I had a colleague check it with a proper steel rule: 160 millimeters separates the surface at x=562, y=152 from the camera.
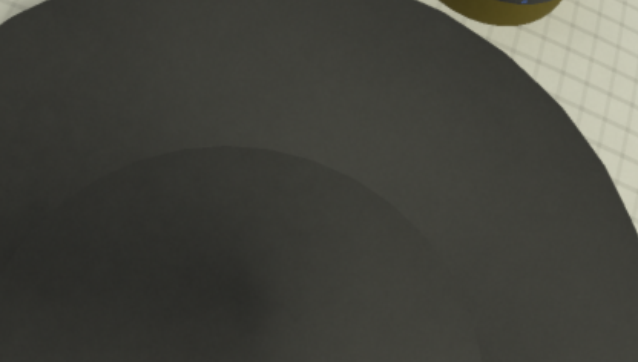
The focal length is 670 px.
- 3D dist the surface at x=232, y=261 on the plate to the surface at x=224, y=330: 16 millimeters.
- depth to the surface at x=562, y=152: 160 millimeters.
